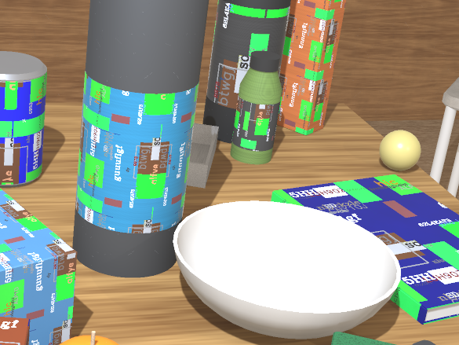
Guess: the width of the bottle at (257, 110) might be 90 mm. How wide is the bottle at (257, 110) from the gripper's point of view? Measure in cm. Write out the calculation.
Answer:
Distance from the camera ≈ 99.7 cm
Endpoints: (237, 104), (278, 110)
Apparent span = √((278 - 237)² + (110 - 104)²) = 41 px
Focal length ≈ 980 px
Real span = distance from the camera · apparent span / focal length = 99.7 · 41 / 980 = 4.2 cm
